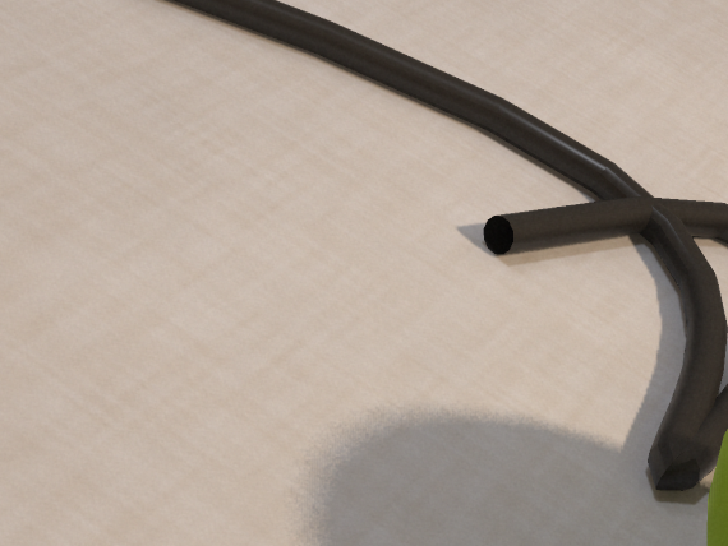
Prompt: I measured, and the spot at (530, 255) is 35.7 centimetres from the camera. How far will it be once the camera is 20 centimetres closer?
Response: It works out to 15.7 centimetres.

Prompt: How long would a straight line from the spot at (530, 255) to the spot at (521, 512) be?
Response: I get 7 centimetres.

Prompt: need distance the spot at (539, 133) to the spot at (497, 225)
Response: 3.4 centimetres

